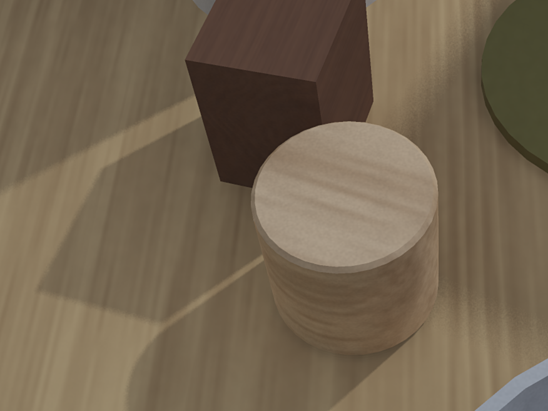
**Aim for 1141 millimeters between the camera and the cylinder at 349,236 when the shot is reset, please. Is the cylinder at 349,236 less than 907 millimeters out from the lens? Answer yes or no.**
yes

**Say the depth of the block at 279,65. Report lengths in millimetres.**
about 244 millimeters

